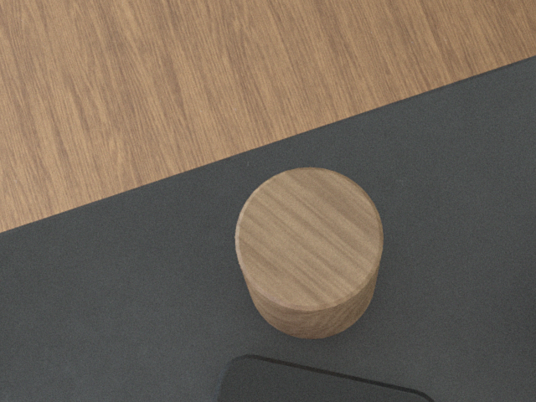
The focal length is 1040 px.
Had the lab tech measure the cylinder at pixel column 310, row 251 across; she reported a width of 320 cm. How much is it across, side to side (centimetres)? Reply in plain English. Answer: Roughly 4.1 cm. The 320 cm figure must have the wrong number or unit.
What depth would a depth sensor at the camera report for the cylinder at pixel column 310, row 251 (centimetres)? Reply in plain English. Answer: That's 29.3 cm.
